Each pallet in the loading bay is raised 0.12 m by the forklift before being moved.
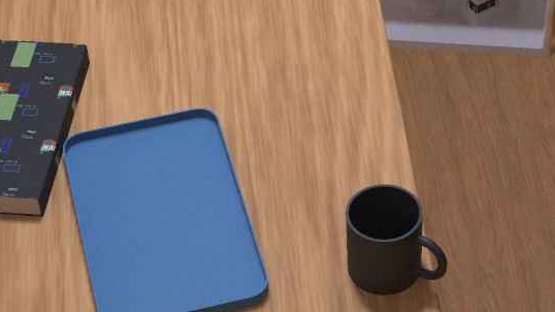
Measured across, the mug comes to 0.08 m.
